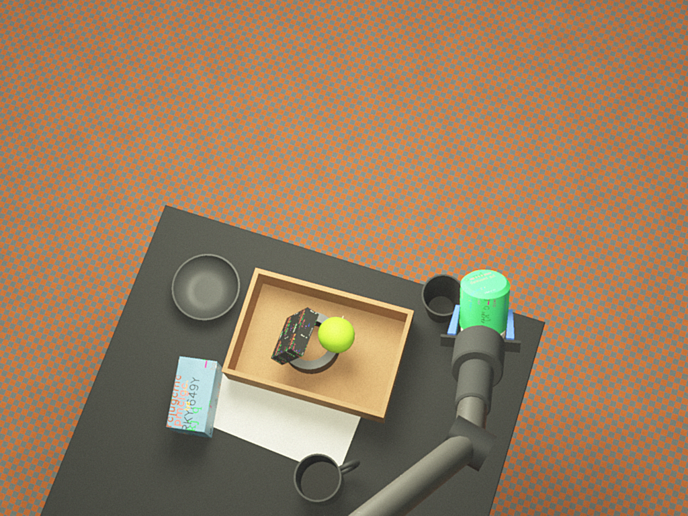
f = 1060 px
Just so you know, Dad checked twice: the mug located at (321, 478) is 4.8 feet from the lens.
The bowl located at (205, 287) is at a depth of 5.1 feet.
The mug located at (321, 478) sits 4.8 feet from the camera.
